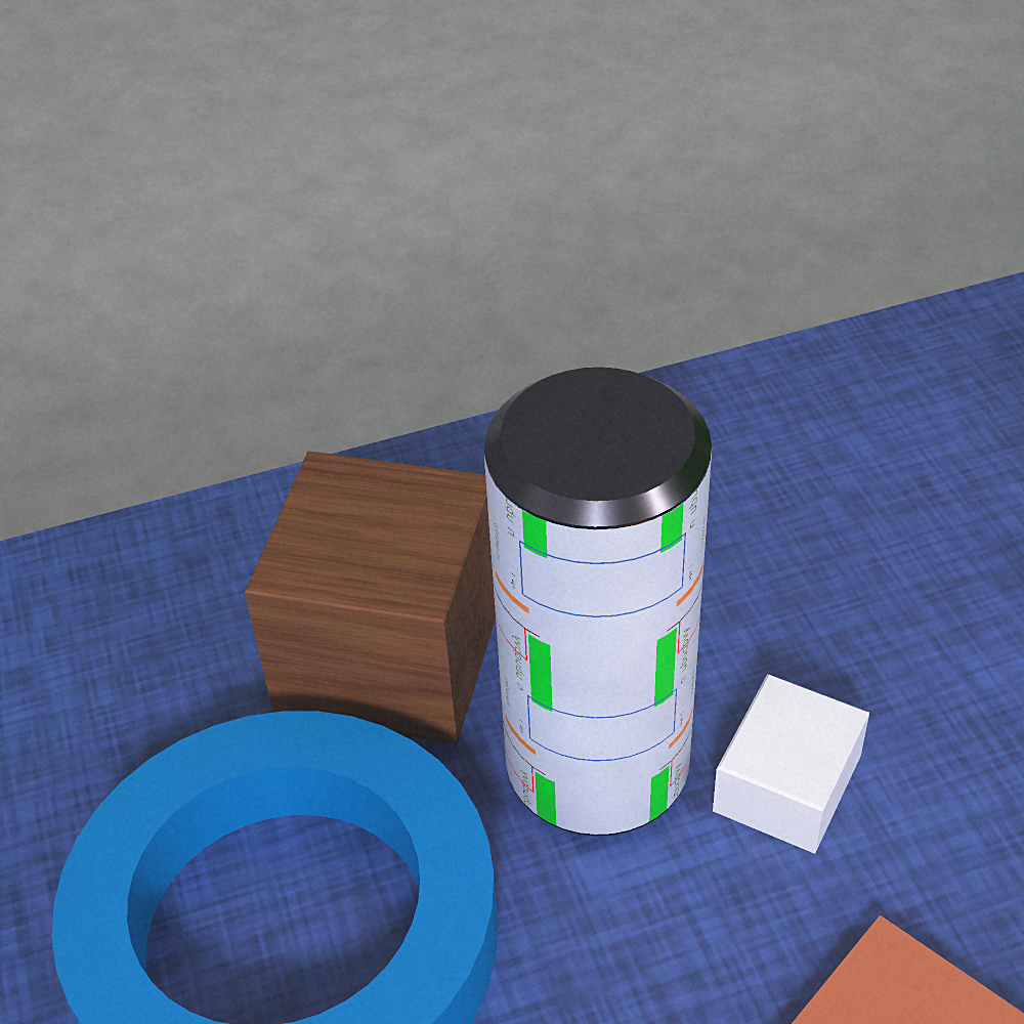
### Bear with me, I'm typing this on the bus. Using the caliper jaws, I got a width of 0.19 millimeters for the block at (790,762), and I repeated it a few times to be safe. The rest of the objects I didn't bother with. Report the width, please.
It looks closer to 33 millimeters, so I'd double-check that 0.19 millimeters.

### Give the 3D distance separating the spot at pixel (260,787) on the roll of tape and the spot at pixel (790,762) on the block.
147 millimeters

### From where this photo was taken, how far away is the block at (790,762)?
443 millimeters

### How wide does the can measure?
51 millimeters

